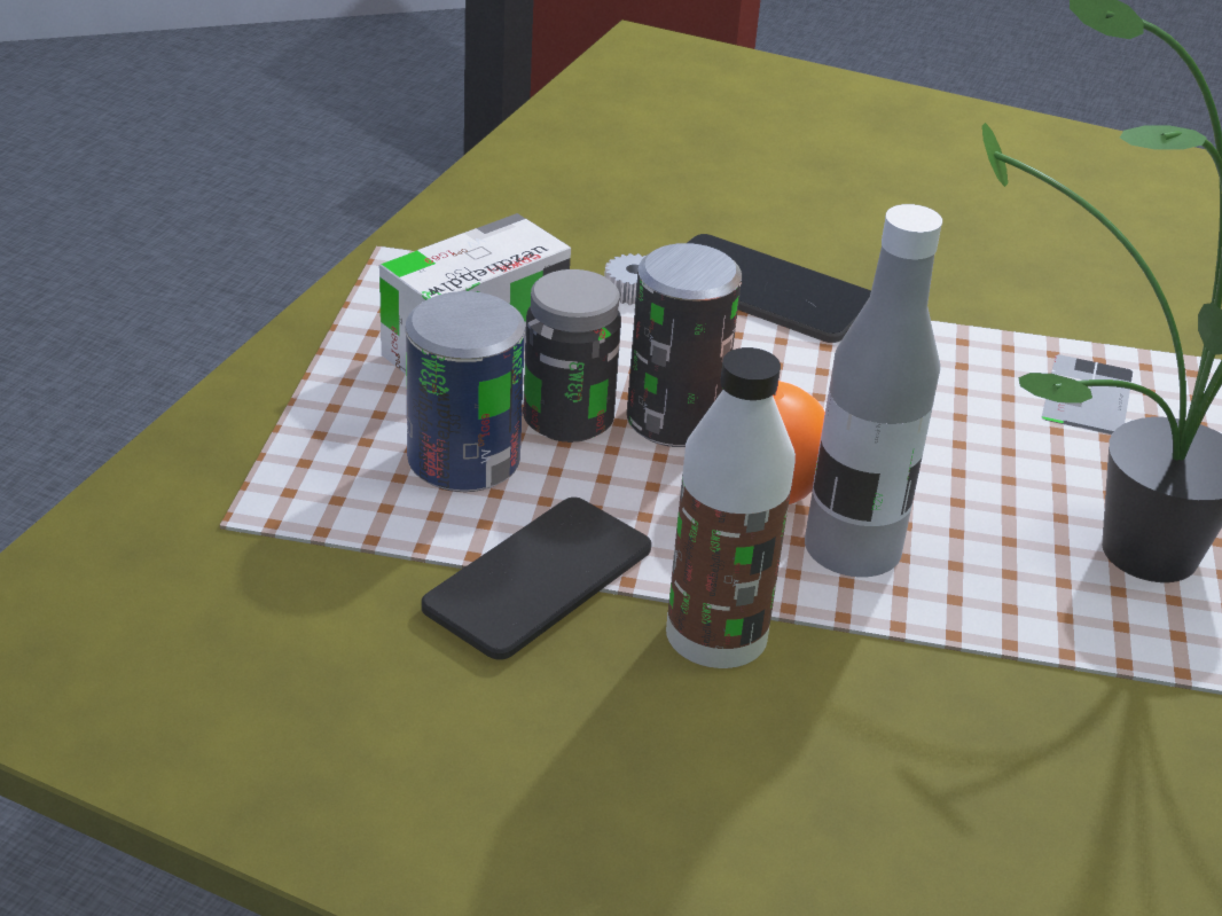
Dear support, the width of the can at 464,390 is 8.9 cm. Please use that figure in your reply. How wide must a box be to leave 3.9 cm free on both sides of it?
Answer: 16.7 cm.
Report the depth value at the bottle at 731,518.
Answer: 115.5 cm.
